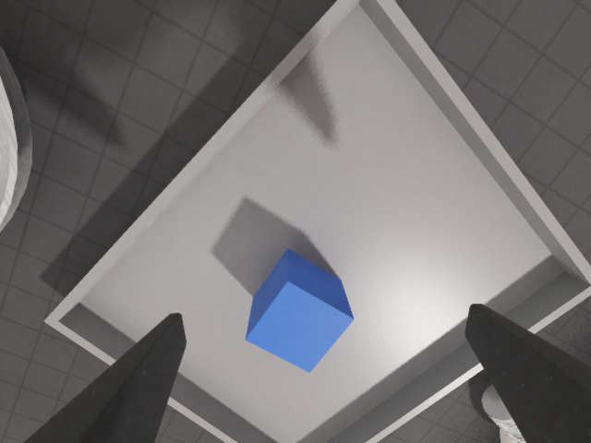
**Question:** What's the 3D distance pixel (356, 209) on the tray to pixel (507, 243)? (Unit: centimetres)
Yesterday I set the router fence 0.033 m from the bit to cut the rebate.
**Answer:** 9.6 cm.

